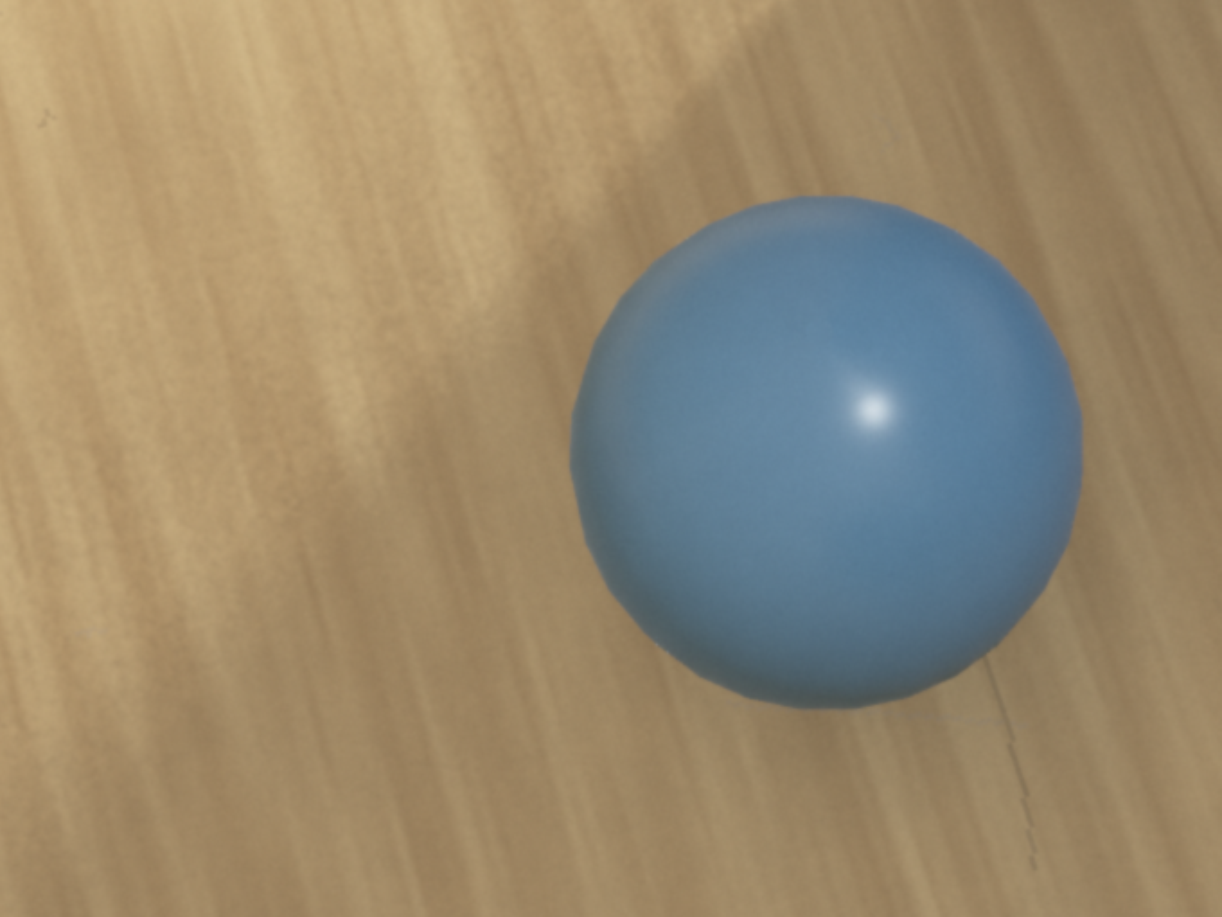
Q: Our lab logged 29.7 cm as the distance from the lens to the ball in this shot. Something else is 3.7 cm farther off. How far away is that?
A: Going by the figure you gave, it's 33.4 cm.
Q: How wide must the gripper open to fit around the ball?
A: 4.3 cm
